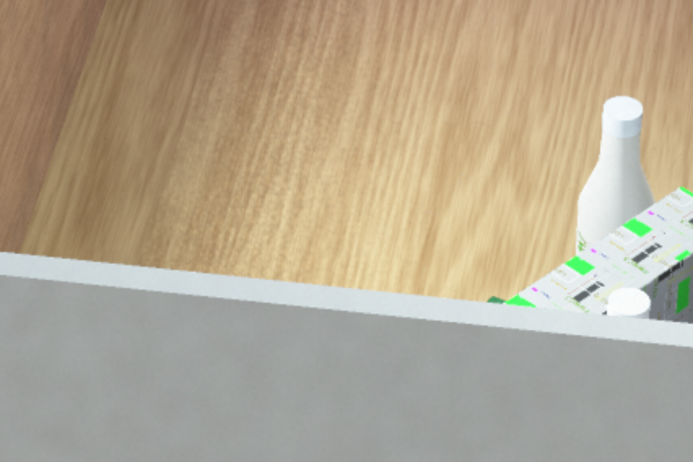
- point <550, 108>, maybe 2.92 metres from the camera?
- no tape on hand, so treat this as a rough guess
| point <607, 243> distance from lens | 2.77 metres |
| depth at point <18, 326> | 2.16 metres |
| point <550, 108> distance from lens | 3.2 metres |
